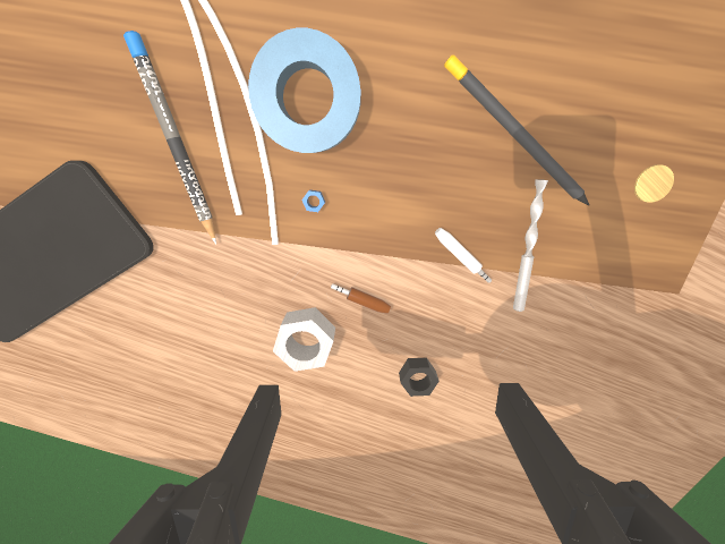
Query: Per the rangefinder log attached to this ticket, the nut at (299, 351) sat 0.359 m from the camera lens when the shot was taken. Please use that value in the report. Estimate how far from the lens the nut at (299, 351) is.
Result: 0.359 m.
